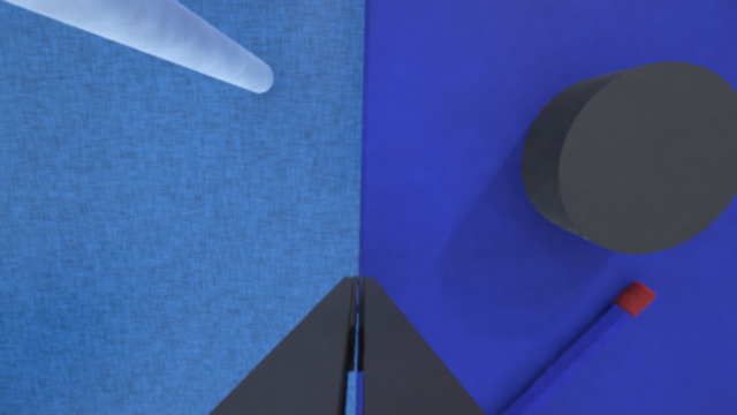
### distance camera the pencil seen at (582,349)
around 14.3 centimetres

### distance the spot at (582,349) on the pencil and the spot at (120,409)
around 164.6 centimetres

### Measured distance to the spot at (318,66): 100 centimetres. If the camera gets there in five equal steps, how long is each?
20 centimetres

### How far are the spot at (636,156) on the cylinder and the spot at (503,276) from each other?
around 6.4 centimetres

